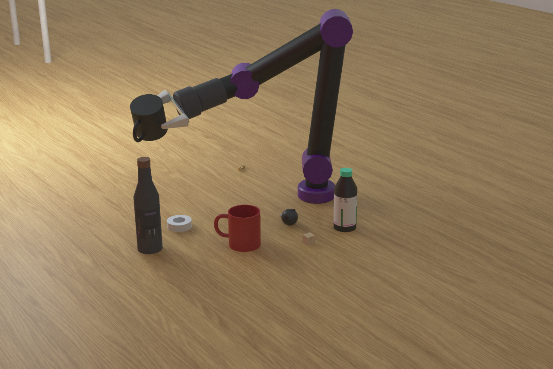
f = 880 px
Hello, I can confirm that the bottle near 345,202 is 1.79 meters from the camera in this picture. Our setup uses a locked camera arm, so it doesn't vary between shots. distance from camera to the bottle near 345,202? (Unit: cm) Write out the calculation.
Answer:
Depth ~ 179.0 cm, as given
So the depth is 179.0 cm.
